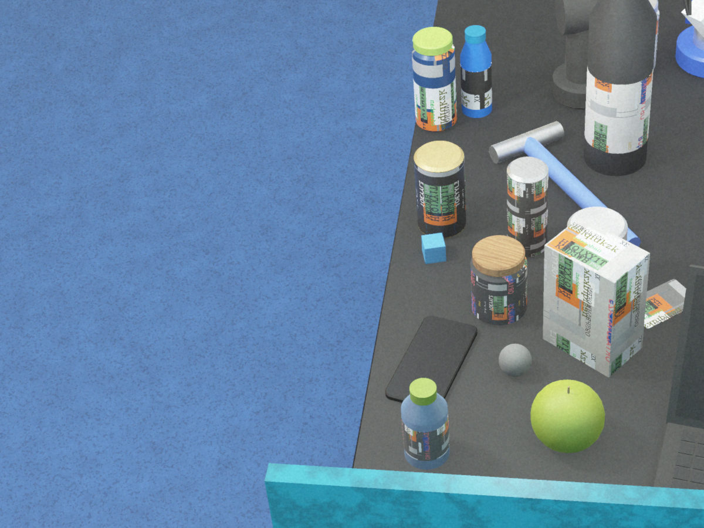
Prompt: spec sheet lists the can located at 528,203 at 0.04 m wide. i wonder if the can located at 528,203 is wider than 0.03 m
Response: Yes.

